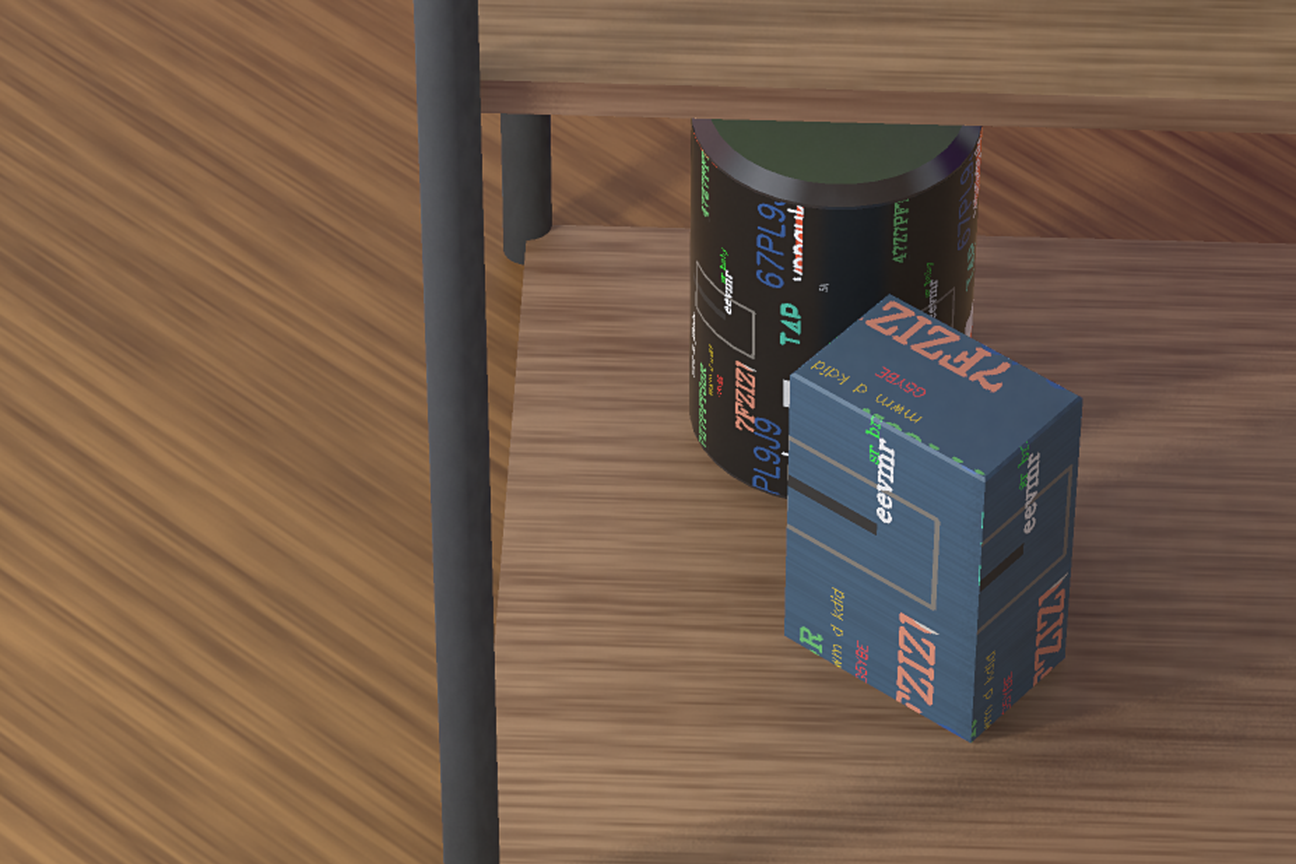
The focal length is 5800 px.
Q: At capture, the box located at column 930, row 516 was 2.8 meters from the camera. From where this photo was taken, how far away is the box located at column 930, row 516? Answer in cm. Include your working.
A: Depth ≈ 280.0 cm (given)
There's nothing to calculate: the depth is 280.0 cm.
